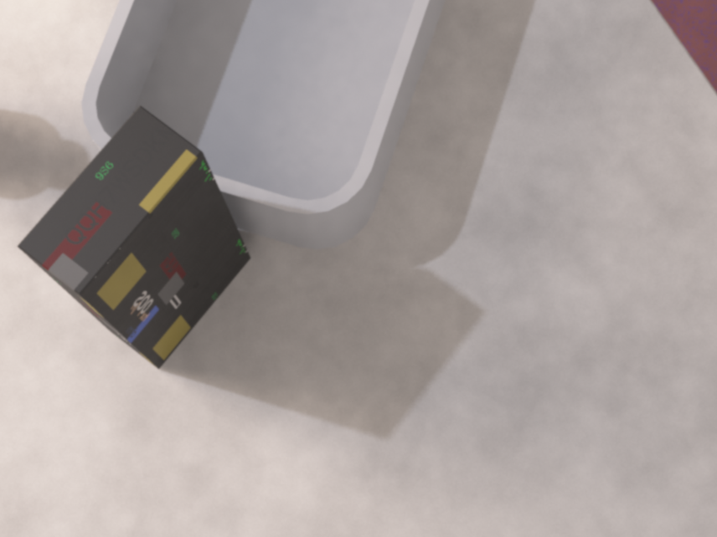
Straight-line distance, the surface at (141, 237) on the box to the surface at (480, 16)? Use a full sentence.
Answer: The distance from the surface at (141, 237) on the box to the surface at (480, 16) is 312 millimeters.
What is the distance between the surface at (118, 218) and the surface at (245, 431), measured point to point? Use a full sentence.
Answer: Taking depth into account, the surface at (118, 218) and the surface at (245, 431) are 203 millimeters apart.
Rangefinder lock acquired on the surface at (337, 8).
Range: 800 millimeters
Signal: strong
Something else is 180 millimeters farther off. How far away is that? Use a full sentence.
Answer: It works out to 980 millimeters.
